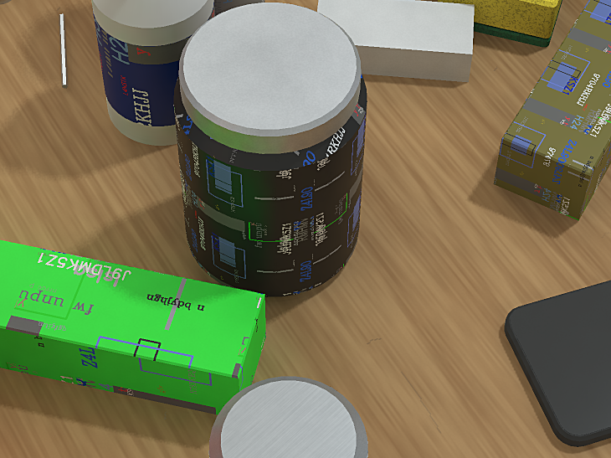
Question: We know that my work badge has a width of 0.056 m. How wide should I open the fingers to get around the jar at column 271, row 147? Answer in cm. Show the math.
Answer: Depth ≈ 62.1 cm
Opposite edges: (178, 149), (363, 149)
Size in the image = 363 − 178 = 185 px
Focal length ≈ 1450 px
Physical size = depth × size in the image ÷ focal length = 62.1 × 185 ÷ 1450 = 7.9 cm
